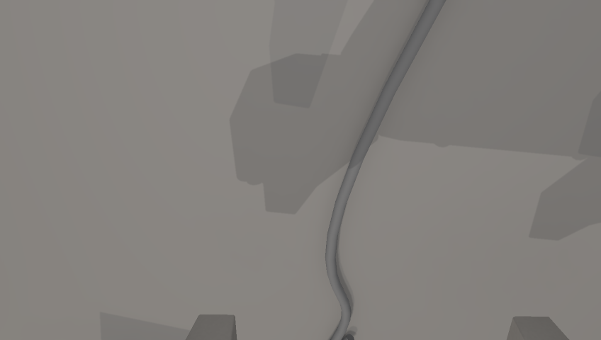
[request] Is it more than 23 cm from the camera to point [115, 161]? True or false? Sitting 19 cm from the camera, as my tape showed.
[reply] False.
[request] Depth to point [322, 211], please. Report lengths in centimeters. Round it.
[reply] 19
